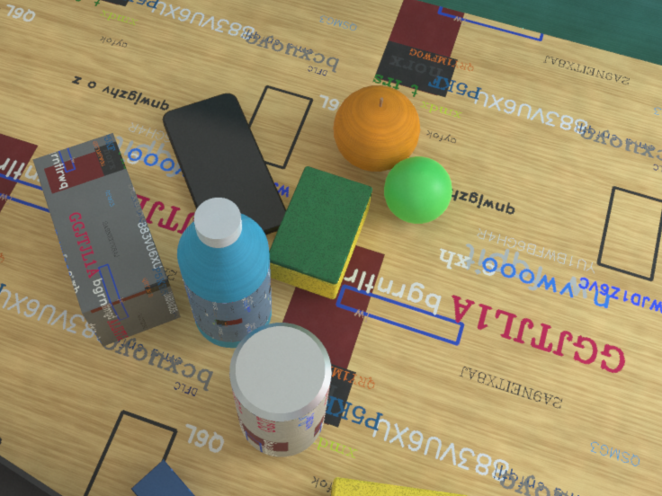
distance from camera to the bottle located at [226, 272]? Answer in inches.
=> About 21.8 inches
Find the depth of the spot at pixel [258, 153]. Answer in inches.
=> About 29 inches
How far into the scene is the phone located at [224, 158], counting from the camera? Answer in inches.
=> About 28.9 inches
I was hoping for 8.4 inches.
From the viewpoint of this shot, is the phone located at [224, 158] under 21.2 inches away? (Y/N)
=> N
